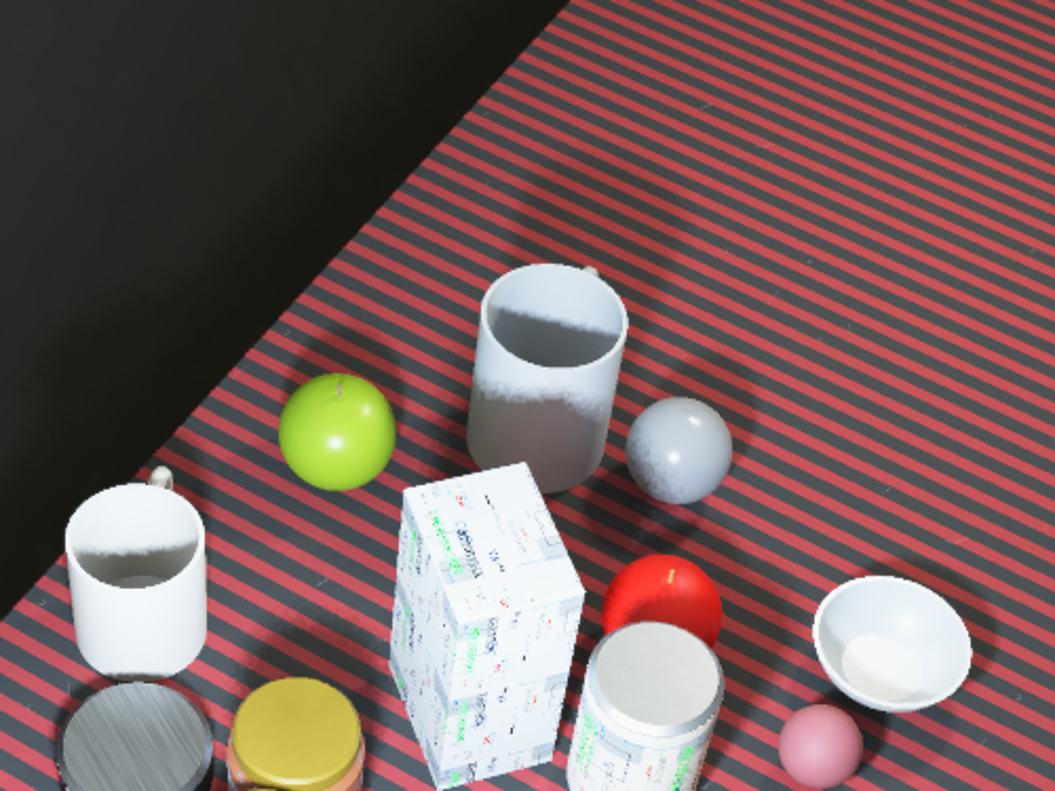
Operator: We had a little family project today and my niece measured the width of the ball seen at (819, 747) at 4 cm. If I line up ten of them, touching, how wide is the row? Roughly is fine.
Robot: 40 cm
